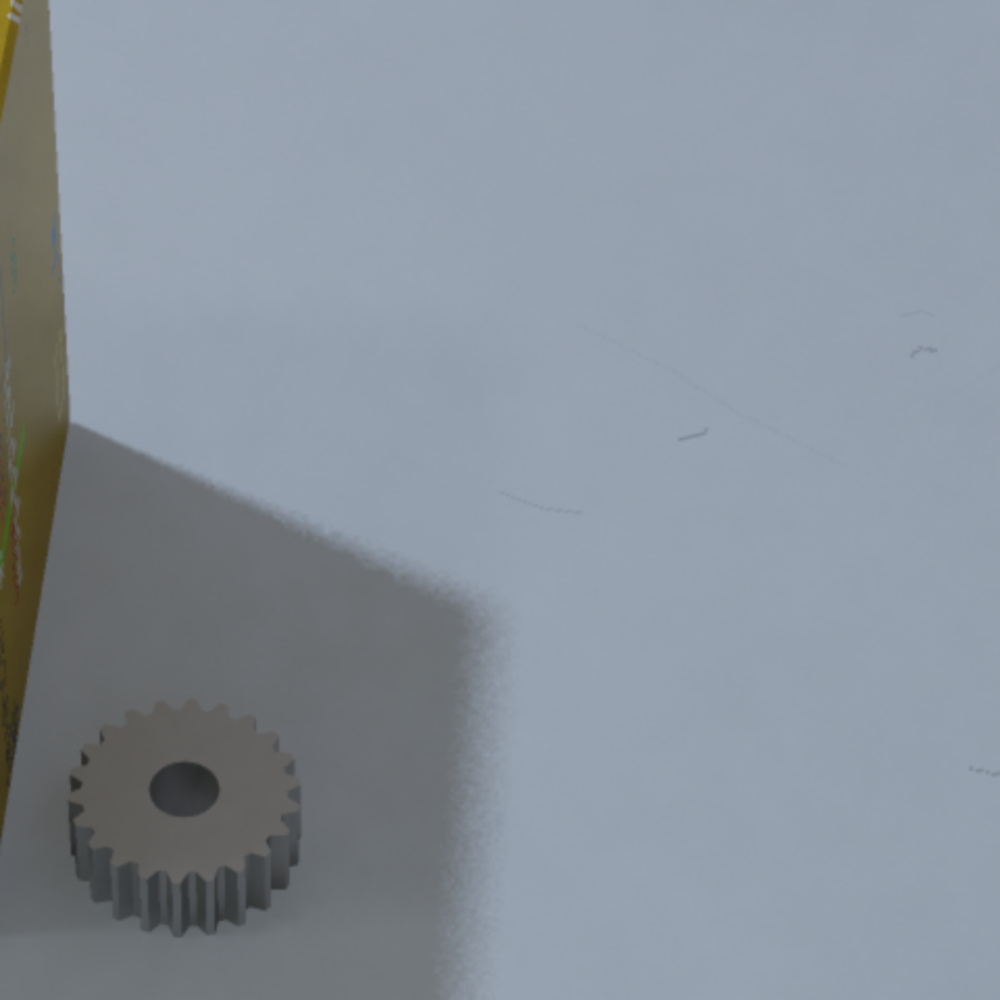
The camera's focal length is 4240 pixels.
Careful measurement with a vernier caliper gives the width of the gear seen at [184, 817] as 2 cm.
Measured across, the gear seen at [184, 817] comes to 2 cm.
